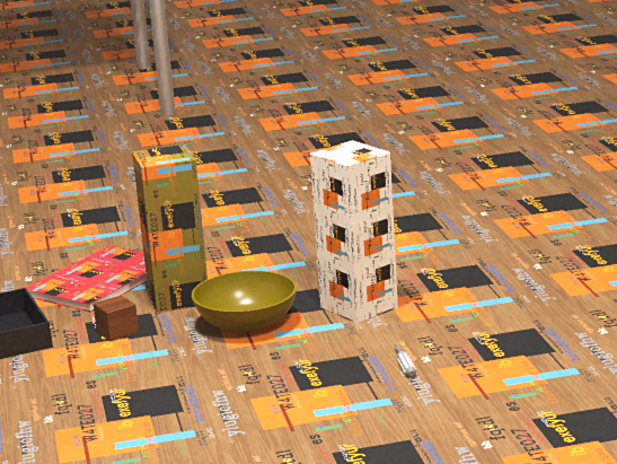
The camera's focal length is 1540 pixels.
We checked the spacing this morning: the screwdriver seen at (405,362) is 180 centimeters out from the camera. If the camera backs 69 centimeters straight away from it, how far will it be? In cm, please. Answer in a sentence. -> It works out to 249 centimeters.
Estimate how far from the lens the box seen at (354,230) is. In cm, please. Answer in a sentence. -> The box seen at (354,230) sits 190 centimeters from the camera.
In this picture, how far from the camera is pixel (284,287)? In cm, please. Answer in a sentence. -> Pixel (284,287) is at a depth of 199 centimeters.
